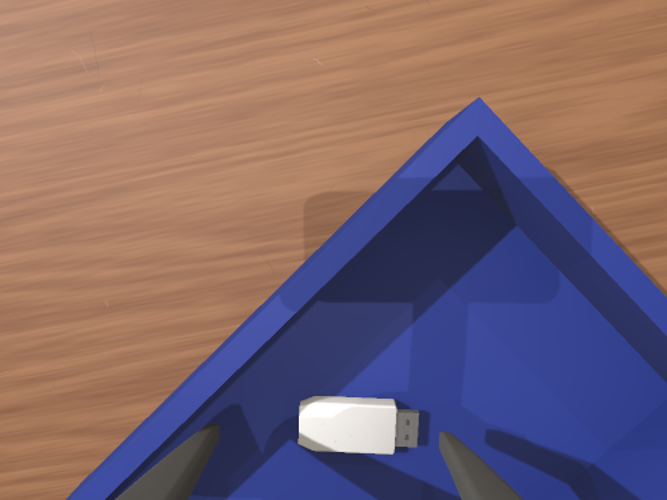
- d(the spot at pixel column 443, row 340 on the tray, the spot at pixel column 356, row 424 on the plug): 0.047 m
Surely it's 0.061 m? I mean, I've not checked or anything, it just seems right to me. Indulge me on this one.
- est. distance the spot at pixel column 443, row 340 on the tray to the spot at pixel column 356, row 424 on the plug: 0.047 m
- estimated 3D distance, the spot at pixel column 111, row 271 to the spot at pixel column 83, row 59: 0.081 m
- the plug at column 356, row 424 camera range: 0.17 m
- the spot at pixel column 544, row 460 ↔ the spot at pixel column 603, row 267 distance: 0.094 m
